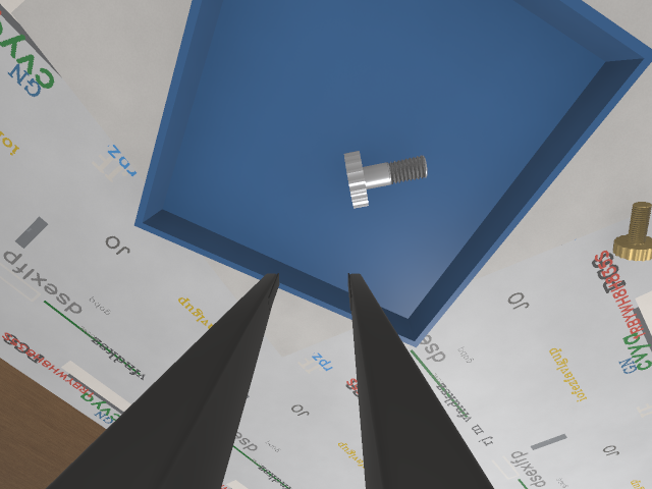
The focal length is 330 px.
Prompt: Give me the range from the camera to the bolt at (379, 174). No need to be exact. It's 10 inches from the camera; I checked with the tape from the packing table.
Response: 10 inches.

